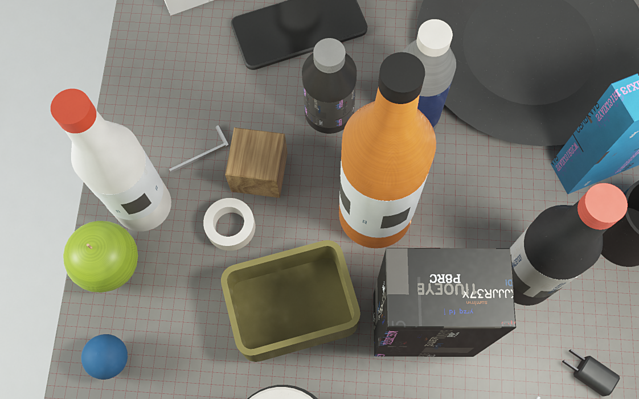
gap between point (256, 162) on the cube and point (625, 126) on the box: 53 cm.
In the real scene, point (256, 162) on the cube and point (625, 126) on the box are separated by 53 cm, point to point.
